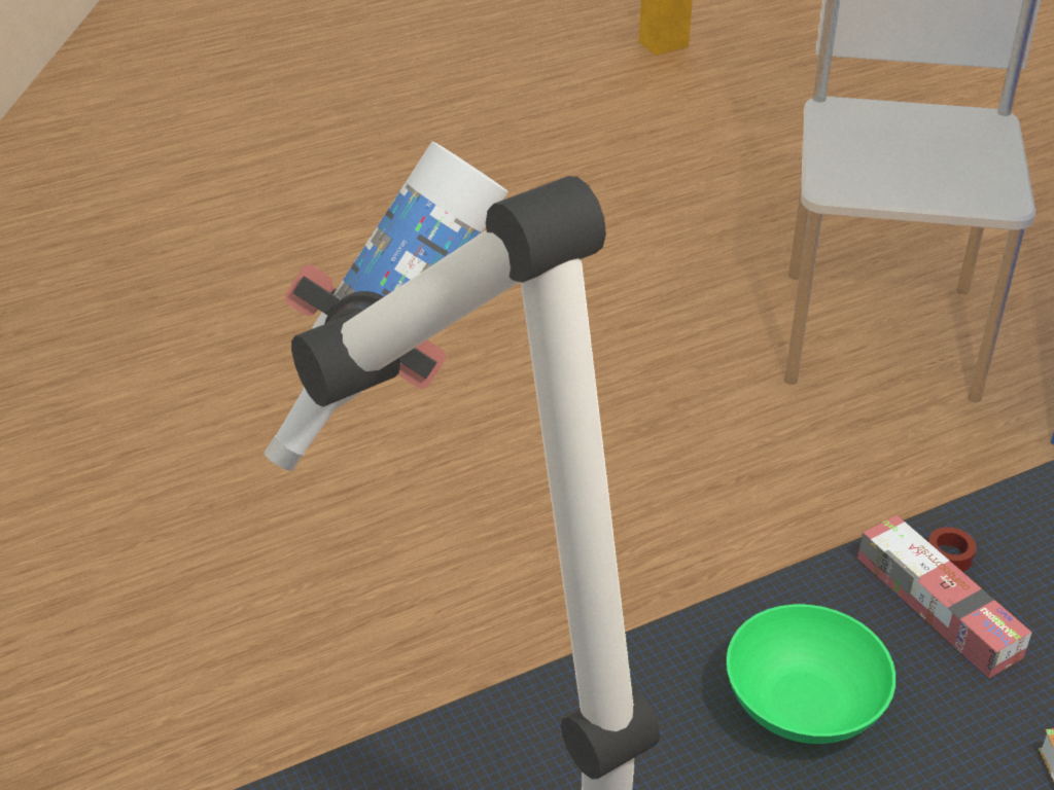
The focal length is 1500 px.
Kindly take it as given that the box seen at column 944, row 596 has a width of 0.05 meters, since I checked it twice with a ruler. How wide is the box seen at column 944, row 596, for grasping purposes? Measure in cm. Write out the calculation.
True size = 5.0 cm (your figure)
No estimate is needed, so the answer is 5.0 cm.
